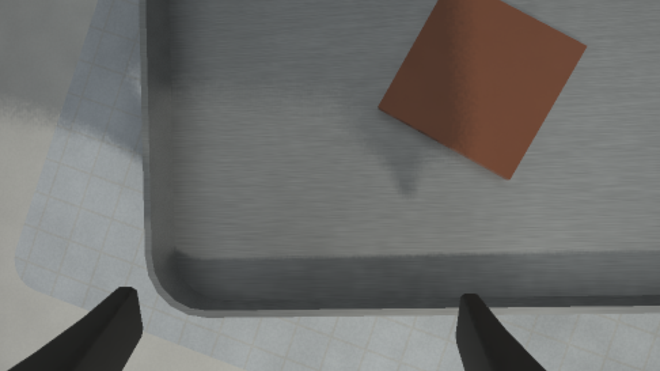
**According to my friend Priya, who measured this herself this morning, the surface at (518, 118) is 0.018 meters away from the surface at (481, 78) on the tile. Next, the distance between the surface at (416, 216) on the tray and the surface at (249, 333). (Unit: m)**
It comes to 0.072 meters.

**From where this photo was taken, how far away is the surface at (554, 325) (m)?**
0.17 meters from the camera.

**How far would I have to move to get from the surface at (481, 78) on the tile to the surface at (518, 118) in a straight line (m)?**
Straight line: 0.018 meters.

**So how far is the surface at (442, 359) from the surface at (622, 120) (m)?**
Straight line: 0.1 meters.

